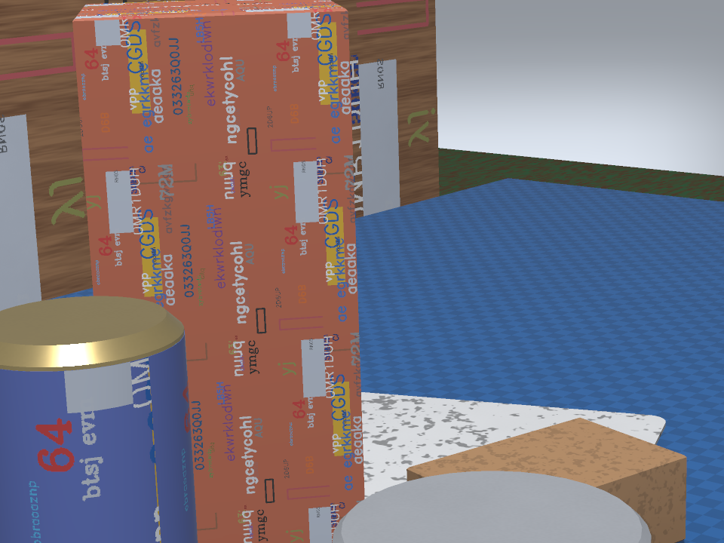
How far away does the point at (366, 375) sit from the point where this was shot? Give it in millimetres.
Approx. 775 millimetres
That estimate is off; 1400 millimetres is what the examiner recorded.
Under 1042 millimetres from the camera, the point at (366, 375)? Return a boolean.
False
